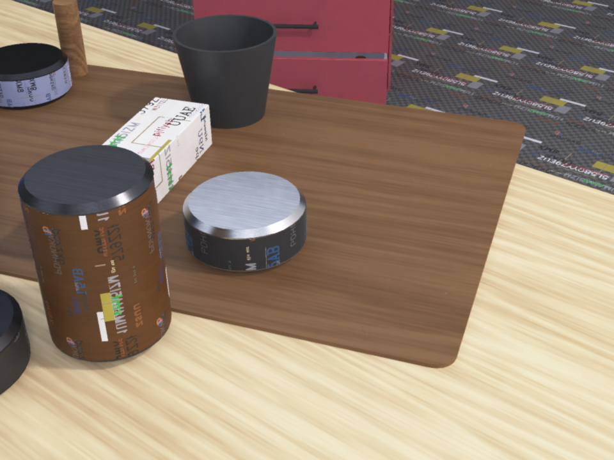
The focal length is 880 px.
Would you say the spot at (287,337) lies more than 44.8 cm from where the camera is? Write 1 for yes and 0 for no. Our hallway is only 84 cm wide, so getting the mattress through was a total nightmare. 1
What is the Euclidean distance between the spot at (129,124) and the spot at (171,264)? The distance is about 15.1 cm.
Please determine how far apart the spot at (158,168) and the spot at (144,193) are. Straight line: 18.3 cm.
